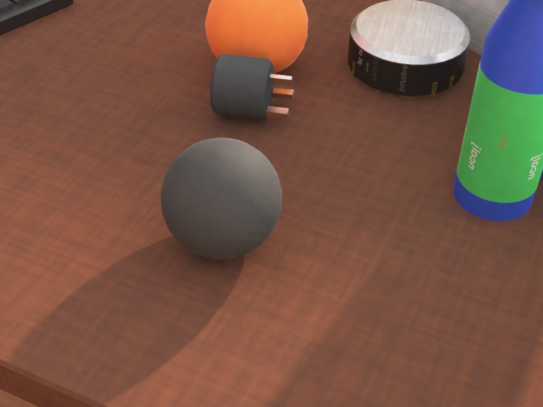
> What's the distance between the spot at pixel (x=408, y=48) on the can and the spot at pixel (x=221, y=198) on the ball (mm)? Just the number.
212
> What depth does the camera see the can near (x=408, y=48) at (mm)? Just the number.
549
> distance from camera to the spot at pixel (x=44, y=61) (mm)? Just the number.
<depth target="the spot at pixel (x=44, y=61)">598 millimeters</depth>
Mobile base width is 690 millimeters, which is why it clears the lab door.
598
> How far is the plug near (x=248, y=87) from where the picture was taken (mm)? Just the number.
519
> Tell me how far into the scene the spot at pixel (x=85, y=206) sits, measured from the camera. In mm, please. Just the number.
484
